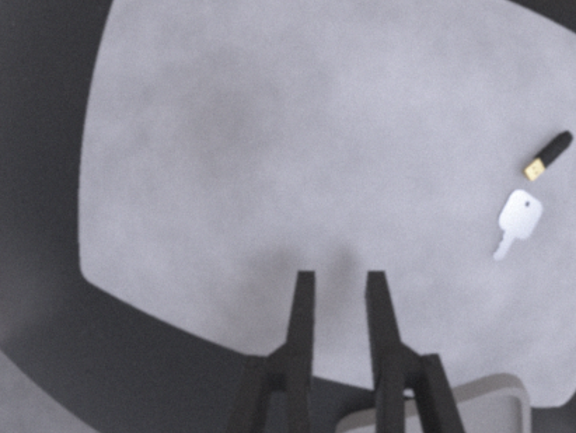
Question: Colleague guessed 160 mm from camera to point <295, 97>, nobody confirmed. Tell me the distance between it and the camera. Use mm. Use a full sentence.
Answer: The distance from the camera to point <295, 97> is 177 mm.

